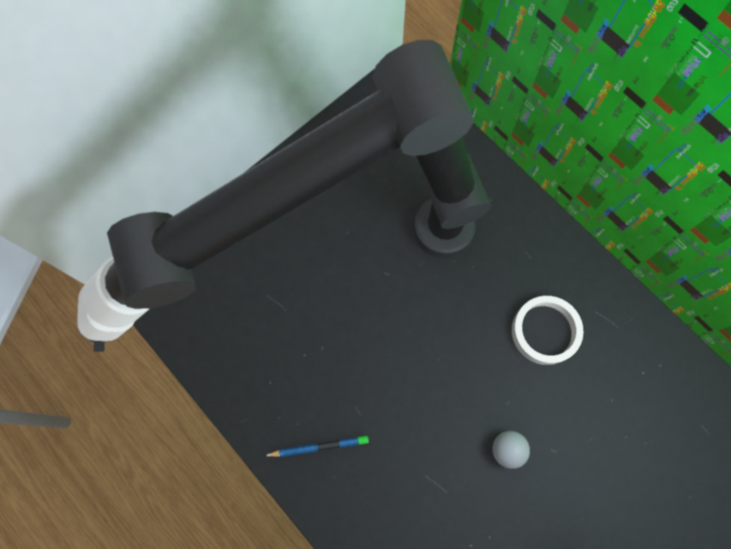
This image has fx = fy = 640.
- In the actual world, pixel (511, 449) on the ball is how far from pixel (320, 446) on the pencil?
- 25.2 cm.
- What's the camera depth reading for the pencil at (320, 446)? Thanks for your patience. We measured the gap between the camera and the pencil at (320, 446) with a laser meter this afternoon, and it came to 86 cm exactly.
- 86 cm.
